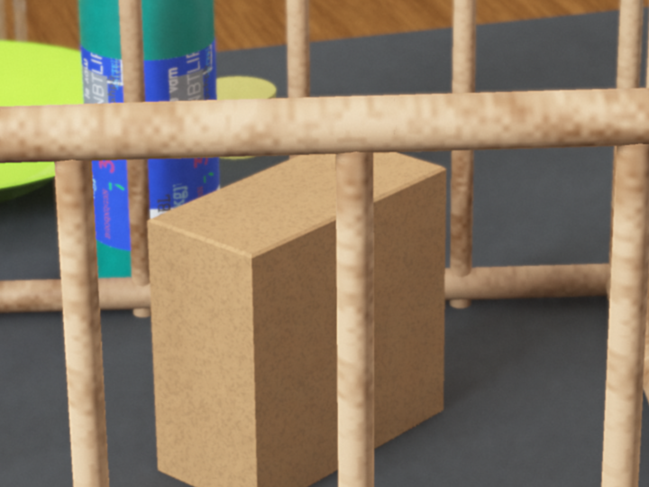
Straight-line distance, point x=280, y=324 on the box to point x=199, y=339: 2.4 cm.
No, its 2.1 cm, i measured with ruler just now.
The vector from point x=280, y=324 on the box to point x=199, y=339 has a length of 2.1 cm.
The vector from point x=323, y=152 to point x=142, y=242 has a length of 28.9 cm.
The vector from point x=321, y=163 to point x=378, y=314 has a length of 4.1 cm.
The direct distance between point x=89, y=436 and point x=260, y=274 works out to 15.1 cm.
